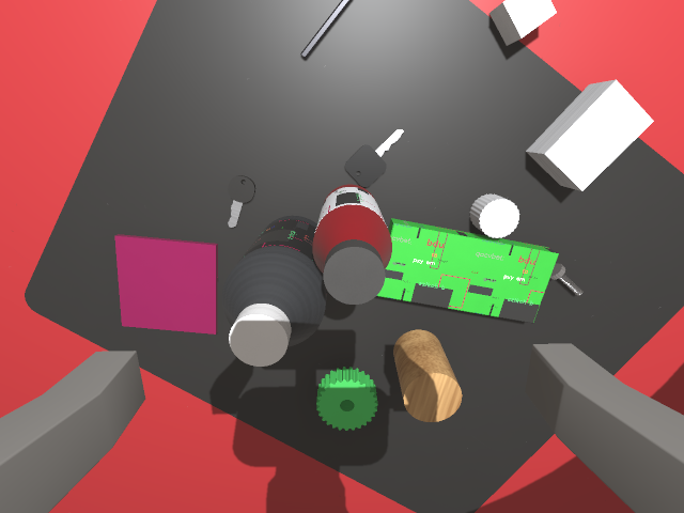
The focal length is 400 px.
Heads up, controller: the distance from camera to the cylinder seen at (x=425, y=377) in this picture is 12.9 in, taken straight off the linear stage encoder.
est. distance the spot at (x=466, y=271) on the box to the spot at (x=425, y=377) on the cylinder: 3.9 in
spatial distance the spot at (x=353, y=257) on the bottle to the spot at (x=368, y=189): 6.4 in
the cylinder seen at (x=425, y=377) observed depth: 12.9 in
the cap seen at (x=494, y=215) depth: 13.1 in
